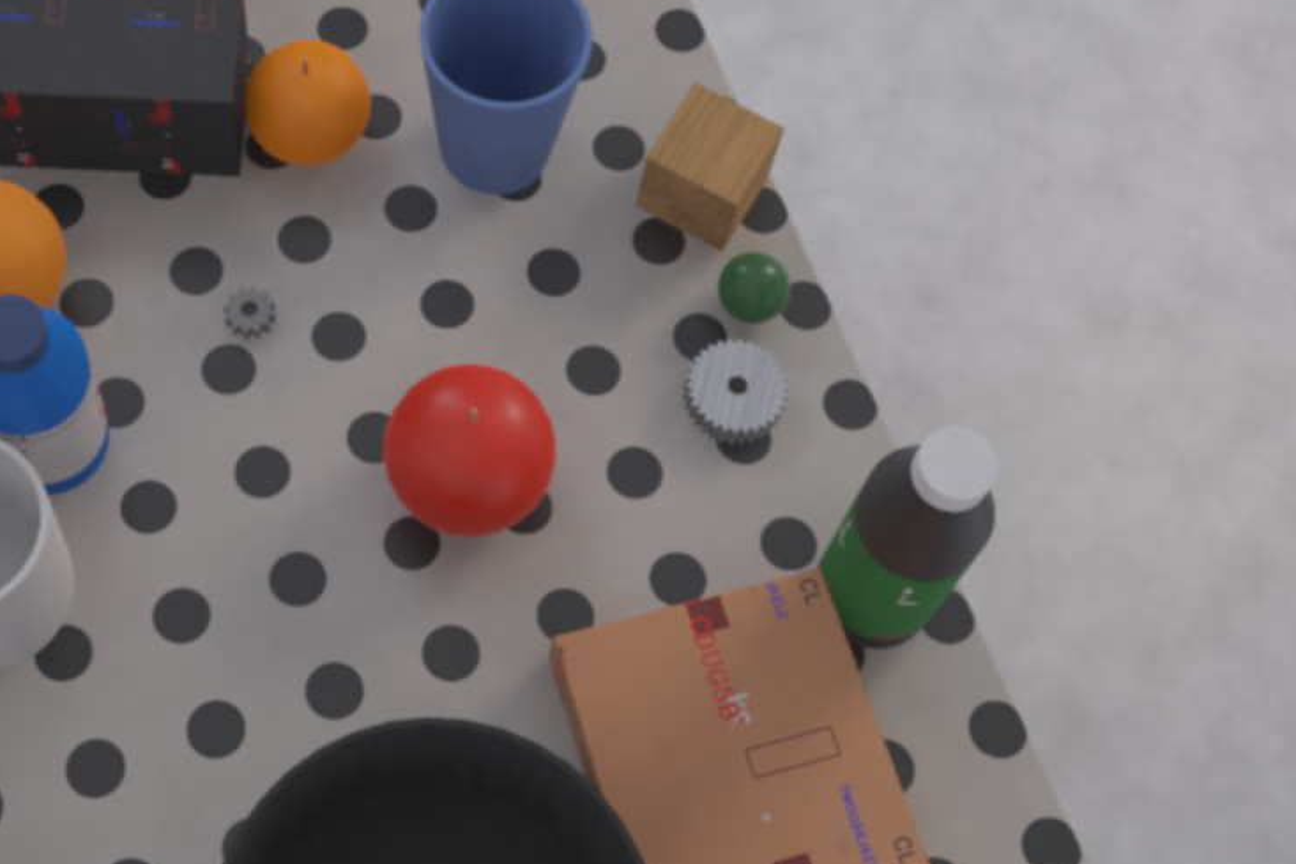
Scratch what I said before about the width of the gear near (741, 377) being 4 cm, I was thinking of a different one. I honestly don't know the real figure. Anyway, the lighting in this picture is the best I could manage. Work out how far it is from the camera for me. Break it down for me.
Actual size ~ 4.6 cm
Endpoints: (687, 373), (783, 411)
Size in the image = sqrt((783 - 687)**2 + (411 - 373)**2) = 103 px
Focal length ~ 2190 px
Depth = focal length * actual size / size in the image = 2190 * 4.6 / 103 = 97.8 cm
